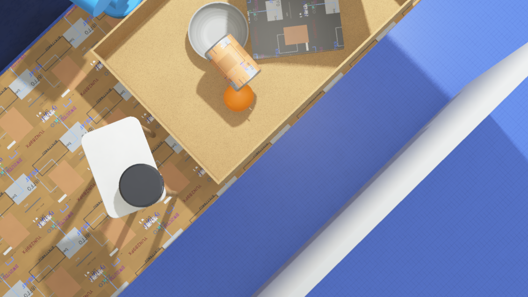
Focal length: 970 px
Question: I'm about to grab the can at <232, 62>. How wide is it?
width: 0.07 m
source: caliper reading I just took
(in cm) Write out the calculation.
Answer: Physical span = 7.0 cm (as stated)
No estimate is needed, so the answer is 7.0 cm.
